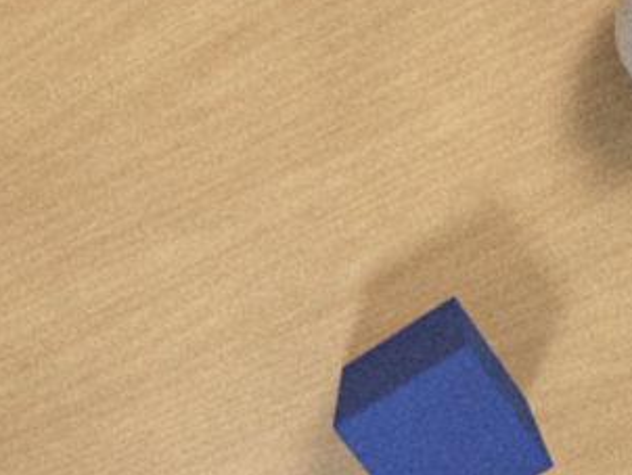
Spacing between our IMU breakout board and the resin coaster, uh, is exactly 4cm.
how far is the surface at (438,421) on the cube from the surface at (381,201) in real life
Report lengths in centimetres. 7
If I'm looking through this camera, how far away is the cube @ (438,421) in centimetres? 19.3
